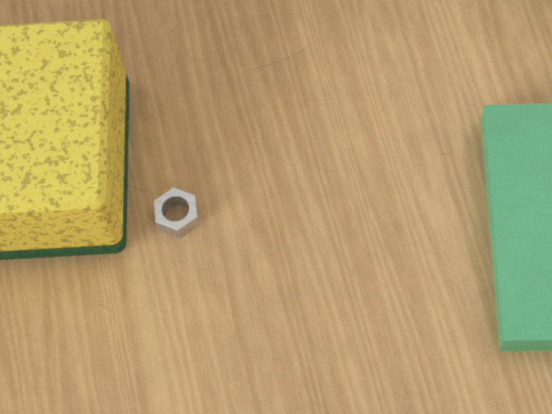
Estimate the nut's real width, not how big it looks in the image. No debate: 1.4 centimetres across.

1.4 centimetres

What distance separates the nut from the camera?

Approx. 38.7 centimetres

